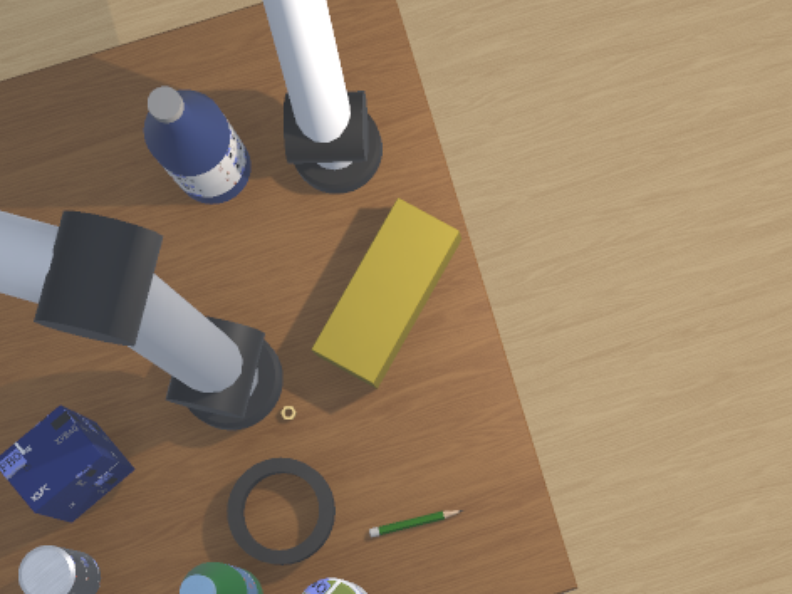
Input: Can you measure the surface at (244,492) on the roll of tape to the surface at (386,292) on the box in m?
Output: Close to 0.24 m.
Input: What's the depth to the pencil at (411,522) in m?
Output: 2.5 m from the camera.
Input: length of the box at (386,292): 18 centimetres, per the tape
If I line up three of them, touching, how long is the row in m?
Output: Going by the figure you gave, it's 0.54 m.
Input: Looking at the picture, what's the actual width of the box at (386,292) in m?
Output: 0.08 m
